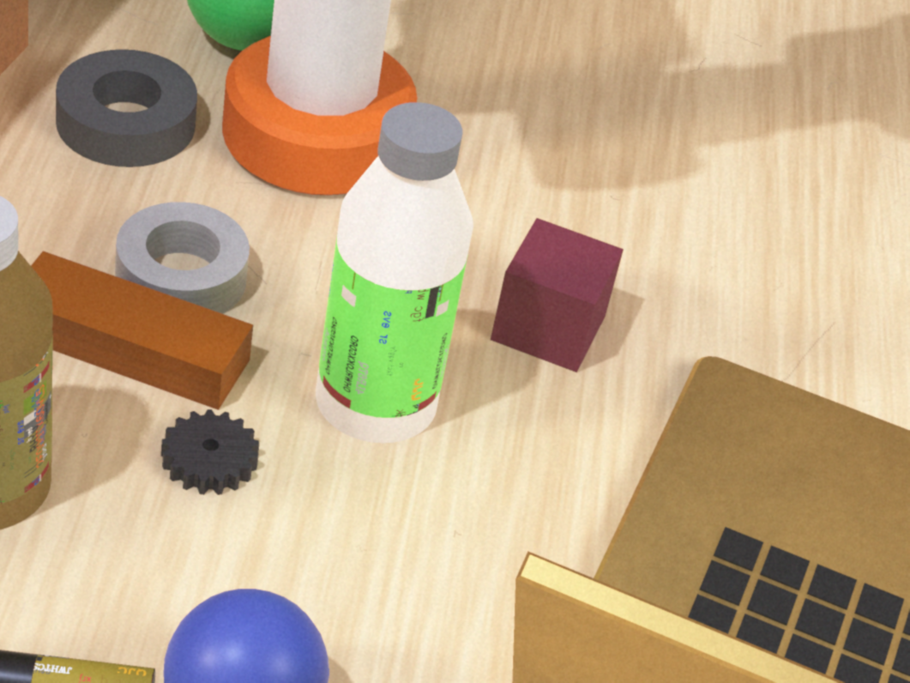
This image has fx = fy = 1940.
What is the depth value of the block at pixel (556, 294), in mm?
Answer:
812mm.
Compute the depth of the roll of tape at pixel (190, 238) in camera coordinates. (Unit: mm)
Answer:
853mm.
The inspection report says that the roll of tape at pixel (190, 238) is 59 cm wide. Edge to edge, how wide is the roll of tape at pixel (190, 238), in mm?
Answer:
It looks closer to 59mm, so I'd double-check that 59 cm.
